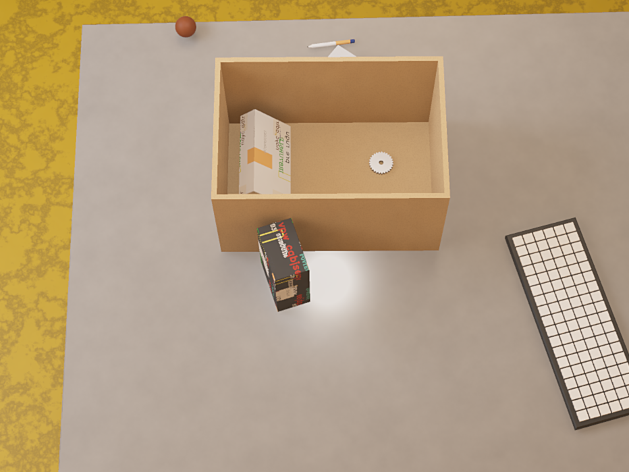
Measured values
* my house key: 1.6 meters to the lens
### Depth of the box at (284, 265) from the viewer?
2.09 meters

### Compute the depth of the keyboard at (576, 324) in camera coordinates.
2.19 meters

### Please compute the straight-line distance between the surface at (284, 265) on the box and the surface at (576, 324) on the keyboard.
0.51 meters

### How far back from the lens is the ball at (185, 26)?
2.4 meters

